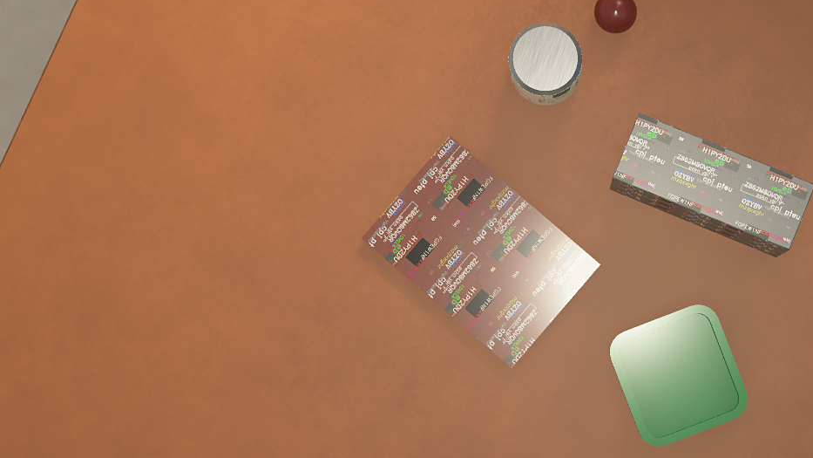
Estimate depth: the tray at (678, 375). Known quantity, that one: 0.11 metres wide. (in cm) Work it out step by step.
Actual span ≈ 11.0 cm (given)
Endpoints: (624, 396), (732, 355)
Apparent span = √((732 - 624)² + (396 - 355)²) = 116 px
Focal length ≈ 3600 px
Depth = focal length × actual span / apparent span = 3600 × 11.0 / 116 = 341.4 cm
